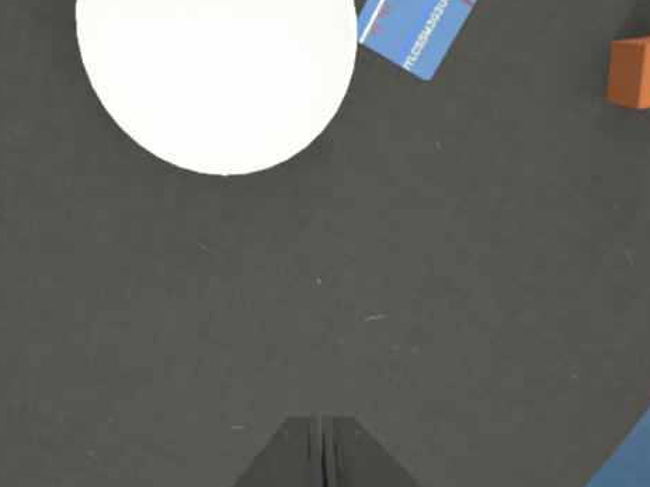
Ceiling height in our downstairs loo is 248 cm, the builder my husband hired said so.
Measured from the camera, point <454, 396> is 42 cm away.
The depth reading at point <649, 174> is 36 cm.
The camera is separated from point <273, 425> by 42 cm.
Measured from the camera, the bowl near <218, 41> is 31 cm away.
